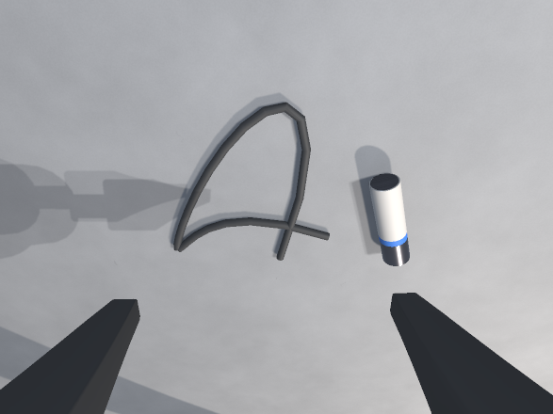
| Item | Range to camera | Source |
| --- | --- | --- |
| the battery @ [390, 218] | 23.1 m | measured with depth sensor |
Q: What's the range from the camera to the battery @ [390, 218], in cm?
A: That 23.1 m doesn't fit this picture. I'd estimate 23.1 cm.
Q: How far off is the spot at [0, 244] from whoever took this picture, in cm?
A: 27.5 cm
